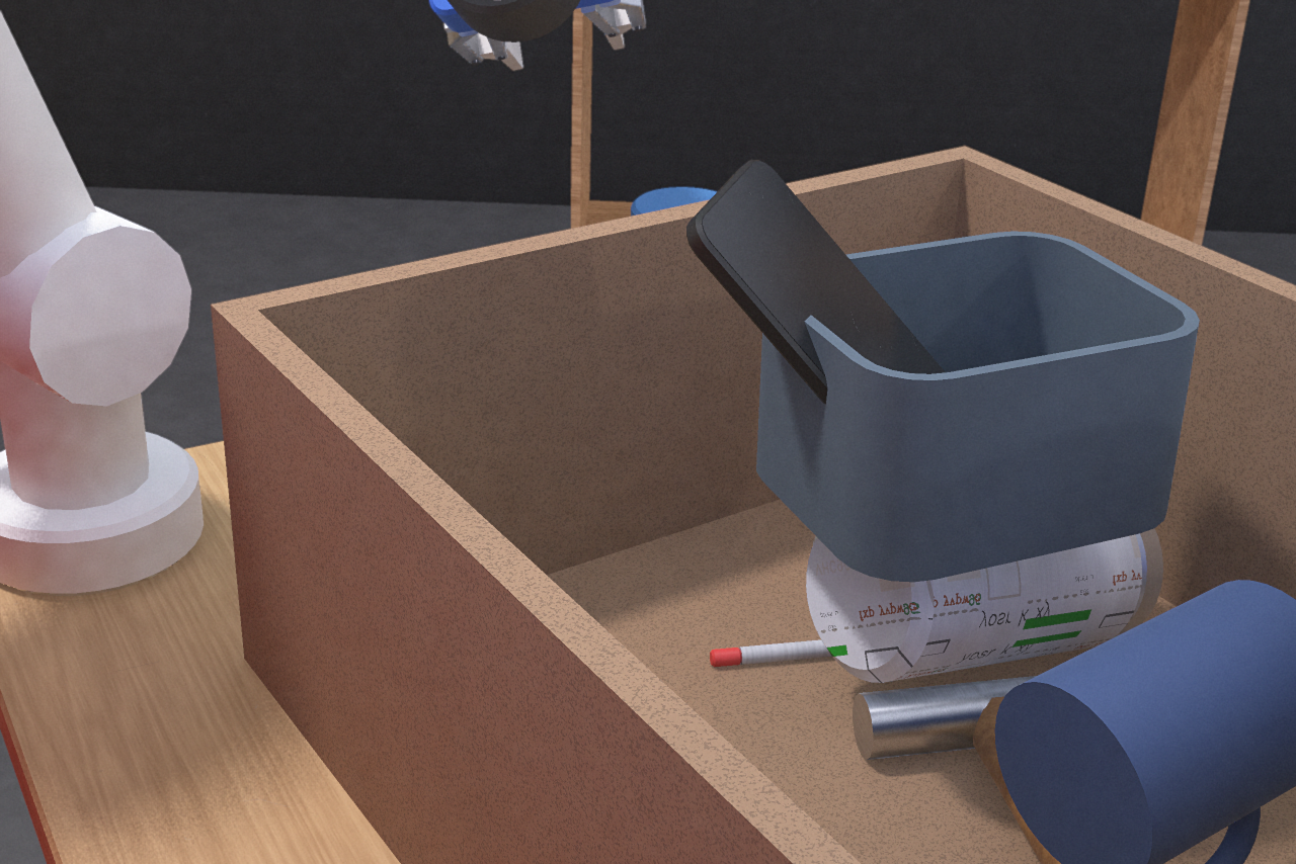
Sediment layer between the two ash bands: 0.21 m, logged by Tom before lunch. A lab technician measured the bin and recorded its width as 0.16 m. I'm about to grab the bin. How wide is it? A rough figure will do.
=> 0.16 m
